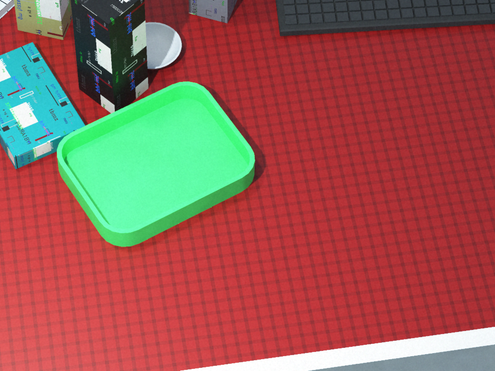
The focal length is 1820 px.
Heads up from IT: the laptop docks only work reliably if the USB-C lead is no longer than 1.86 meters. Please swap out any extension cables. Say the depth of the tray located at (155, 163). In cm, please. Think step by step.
Real size ≈ 24.2 cm
Edges: (78, 201), (233, 123)
Size in pixels = √((233 − 78)² + (201 − 123)²) = 174 px
Distance from the camera = focal length × real size / size in pixels = 1820 × 24.2 / 174 = 253.1 cm
